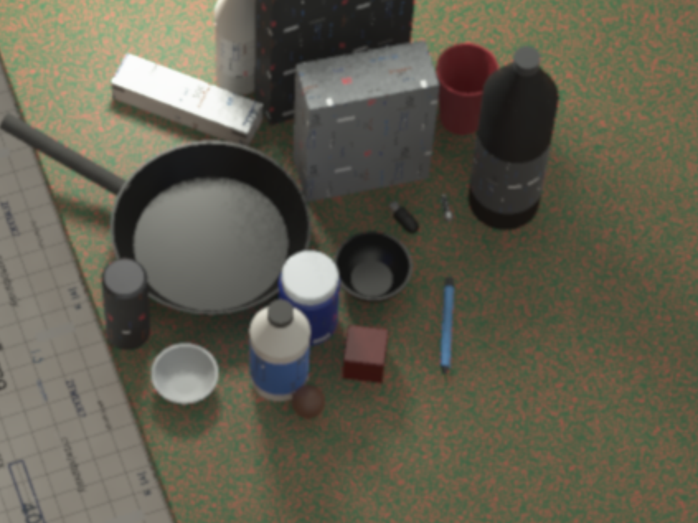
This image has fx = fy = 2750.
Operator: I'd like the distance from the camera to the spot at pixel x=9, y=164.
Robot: roughly 4.47 meters
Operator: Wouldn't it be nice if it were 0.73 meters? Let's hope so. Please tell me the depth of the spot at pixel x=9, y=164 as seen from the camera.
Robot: roughly 4.47 meters
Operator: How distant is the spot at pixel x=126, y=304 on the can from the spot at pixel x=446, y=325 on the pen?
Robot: roughly 0.39 meters
